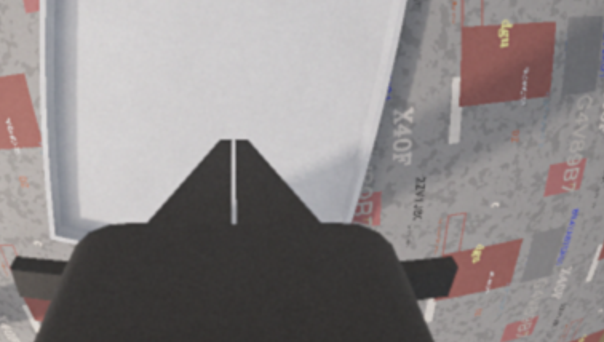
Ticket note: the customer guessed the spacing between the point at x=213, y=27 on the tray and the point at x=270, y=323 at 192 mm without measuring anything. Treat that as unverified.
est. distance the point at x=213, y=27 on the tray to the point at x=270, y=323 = 236 mm.
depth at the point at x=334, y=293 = 83 mm.
